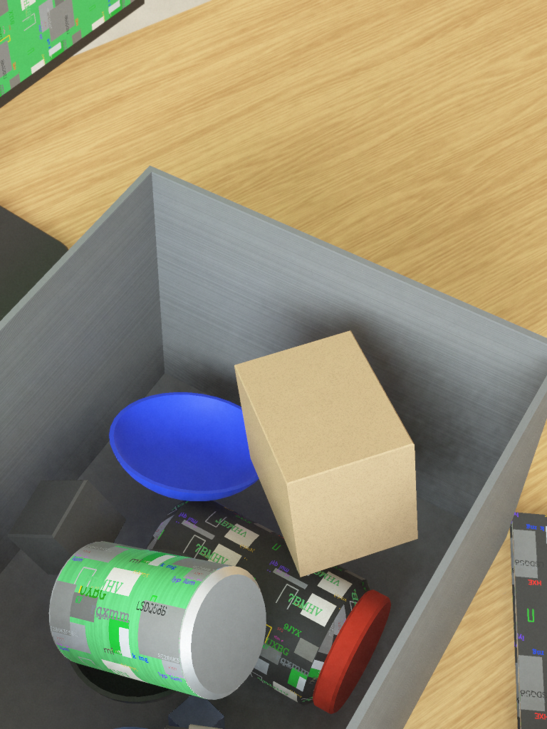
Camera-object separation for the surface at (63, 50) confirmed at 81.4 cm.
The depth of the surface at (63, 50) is 81.4 cm.
